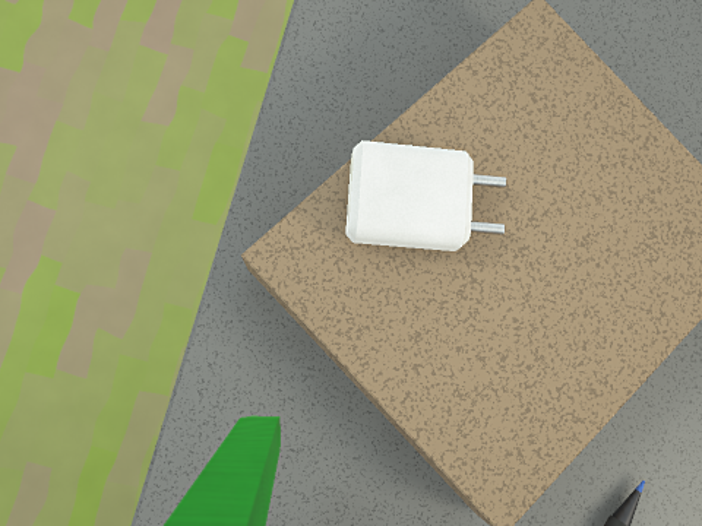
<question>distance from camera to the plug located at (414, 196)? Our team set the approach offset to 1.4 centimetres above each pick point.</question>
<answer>24.1 centimetres</answer>
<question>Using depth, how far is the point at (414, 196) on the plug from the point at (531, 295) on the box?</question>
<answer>6.6 centimetres</answer>
